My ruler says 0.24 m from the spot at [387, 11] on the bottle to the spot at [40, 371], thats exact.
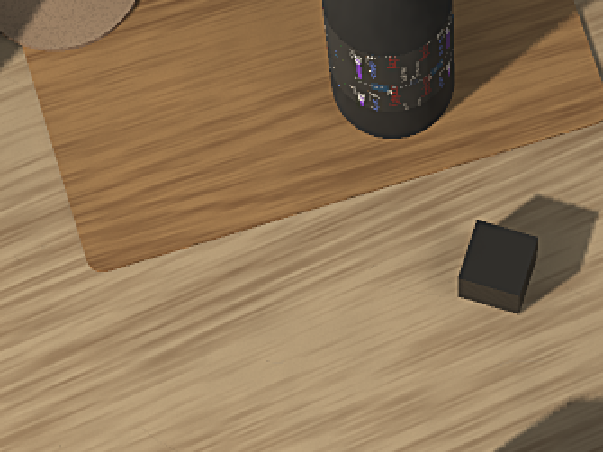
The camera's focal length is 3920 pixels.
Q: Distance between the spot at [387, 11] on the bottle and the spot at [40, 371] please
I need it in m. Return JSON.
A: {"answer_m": 0.24}
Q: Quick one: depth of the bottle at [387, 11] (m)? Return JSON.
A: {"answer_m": 1.61}
